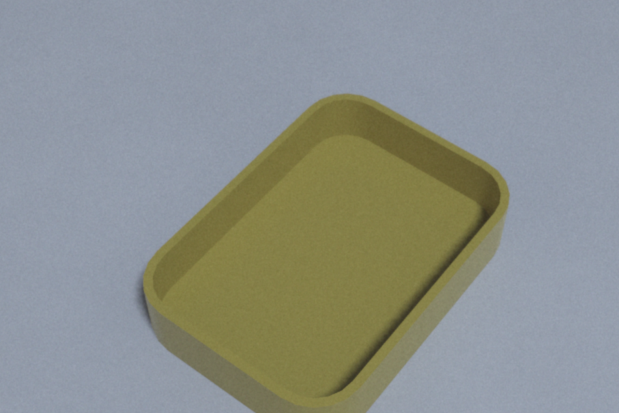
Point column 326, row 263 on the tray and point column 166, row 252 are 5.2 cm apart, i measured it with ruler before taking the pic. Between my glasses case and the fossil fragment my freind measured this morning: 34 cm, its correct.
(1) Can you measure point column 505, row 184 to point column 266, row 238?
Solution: 7.9 cm
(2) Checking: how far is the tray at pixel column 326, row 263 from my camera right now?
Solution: 34.6 cm
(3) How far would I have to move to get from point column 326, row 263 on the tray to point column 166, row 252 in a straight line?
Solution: 5.2 cm
